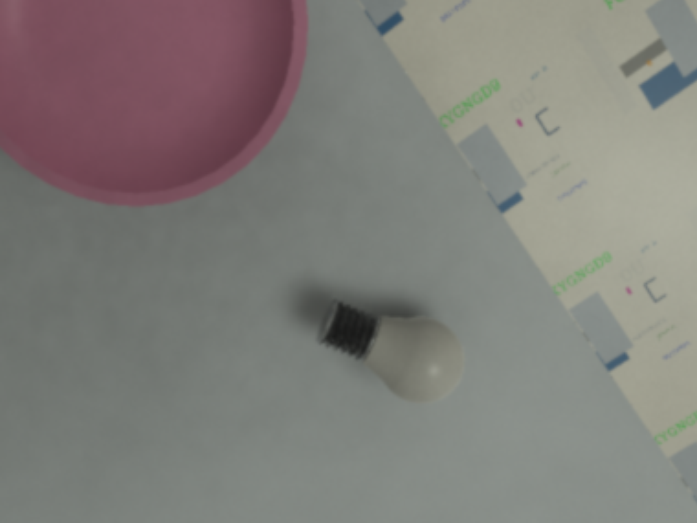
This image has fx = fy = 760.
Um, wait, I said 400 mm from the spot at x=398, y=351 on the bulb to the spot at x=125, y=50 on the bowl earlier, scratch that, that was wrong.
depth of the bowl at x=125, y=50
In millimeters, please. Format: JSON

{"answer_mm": 172}

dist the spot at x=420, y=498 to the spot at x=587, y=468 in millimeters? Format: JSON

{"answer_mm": 45}

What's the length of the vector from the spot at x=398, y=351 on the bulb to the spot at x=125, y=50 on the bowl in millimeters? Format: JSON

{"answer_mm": 93}

